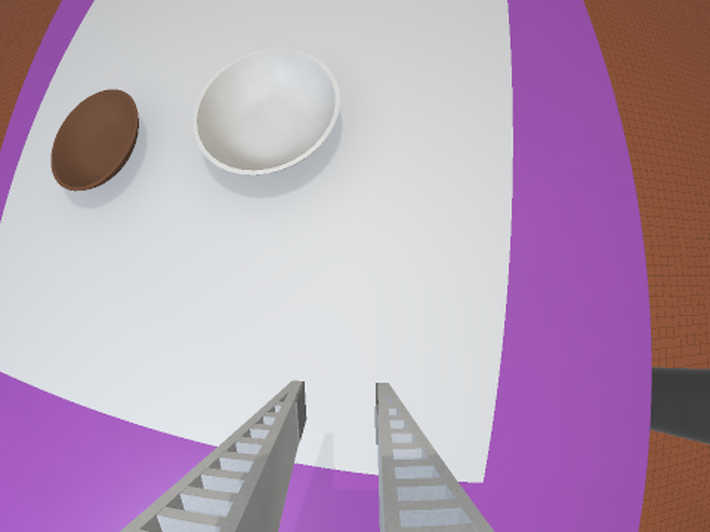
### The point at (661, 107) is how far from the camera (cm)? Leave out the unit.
99.5

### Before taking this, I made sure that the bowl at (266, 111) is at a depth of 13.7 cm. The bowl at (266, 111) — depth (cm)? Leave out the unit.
13.7

